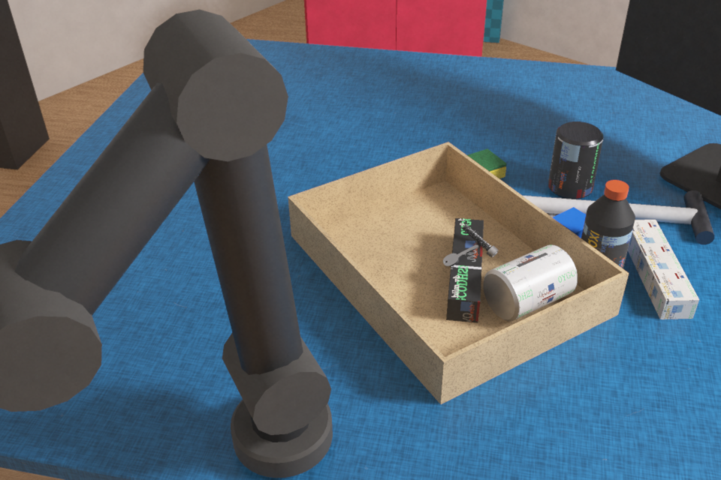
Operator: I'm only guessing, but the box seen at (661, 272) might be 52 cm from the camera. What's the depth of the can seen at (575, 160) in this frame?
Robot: It's 123.6 cm away.
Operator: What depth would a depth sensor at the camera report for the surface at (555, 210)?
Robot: 124 cm from the camera.
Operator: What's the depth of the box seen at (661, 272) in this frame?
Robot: Roughly 108.1 cm from the viewpoint.
